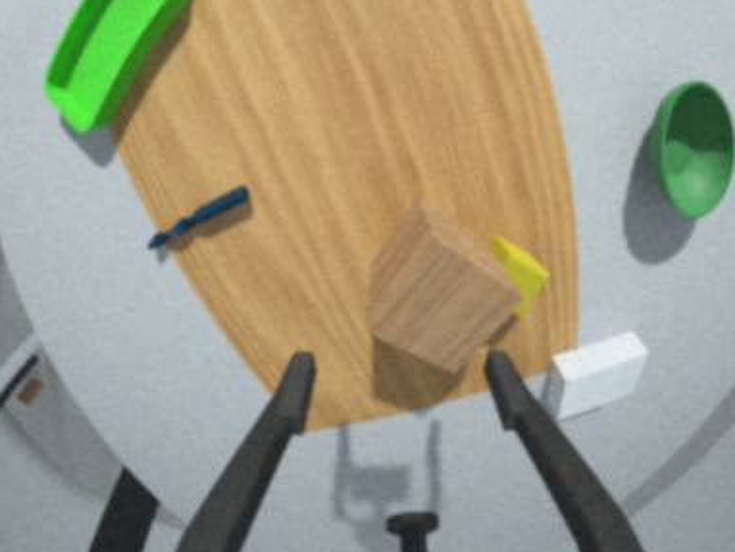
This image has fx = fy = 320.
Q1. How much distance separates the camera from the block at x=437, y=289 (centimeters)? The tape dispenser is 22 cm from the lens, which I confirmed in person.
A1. 13.4 cm

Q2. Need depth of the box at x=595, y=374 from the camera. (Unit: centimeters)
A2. 21.2 cm

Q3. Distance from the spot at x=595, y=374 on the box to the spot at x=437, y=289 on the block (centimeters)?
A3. 19.2 cm

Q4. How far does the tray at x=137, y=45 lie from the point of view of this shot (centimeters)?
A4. 12.4 cm

